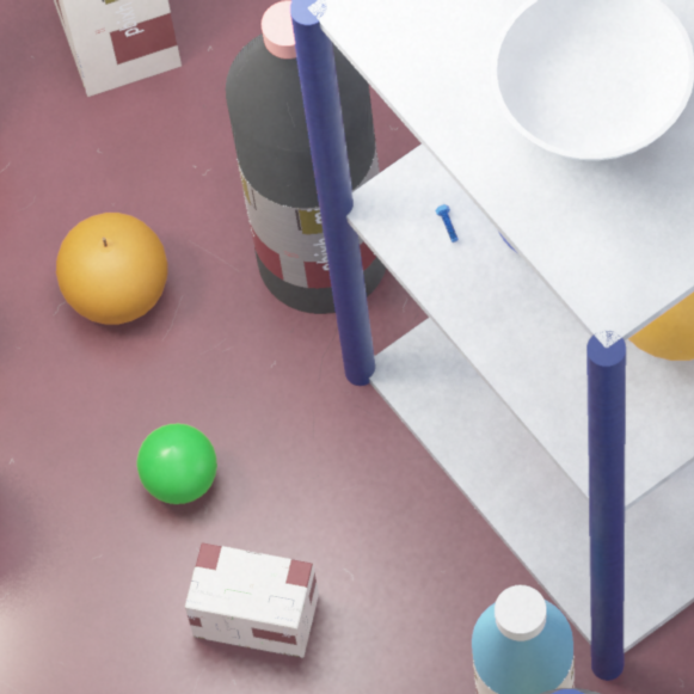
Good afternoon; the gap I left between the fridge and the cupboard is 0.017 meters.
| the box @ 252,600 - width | 0.08 meters |
